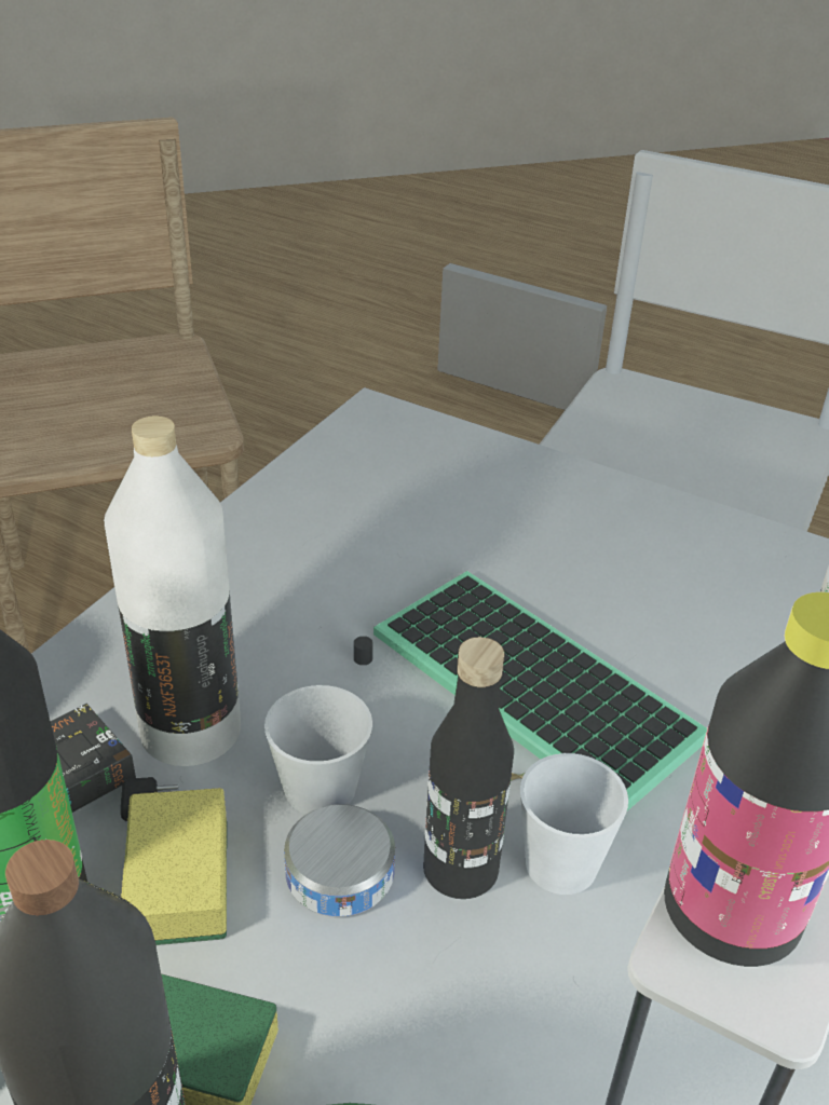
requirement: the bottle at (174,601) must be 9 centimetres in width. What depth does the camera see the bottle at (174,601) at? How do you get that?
Physical size ≈ 8.5 cm
Edges: (117, 599), (227, 581)
Size in the image = √((227 − 117)² + (599 − 581)²) = 111 px
Focal length ≈ 1150 px
Distance from the camera = focal length × physical size ÷ size in the image = 1150 × 8.5 ÷ 111 = 88.1 cm
